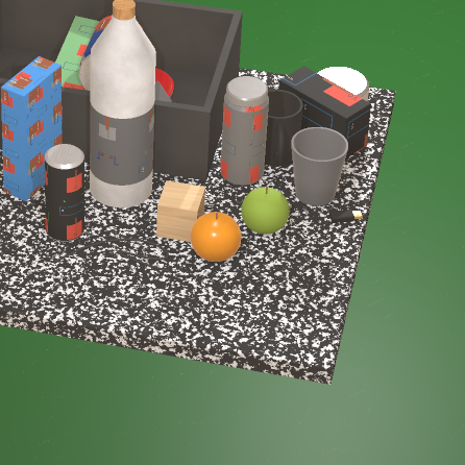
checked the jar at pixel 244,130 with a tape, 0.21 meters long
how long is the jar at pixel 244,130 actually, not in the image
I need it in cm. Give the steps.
Actual size ~ 21.0 cm (as stated)
There's nothing to calculate: the length is 21.0 cm.
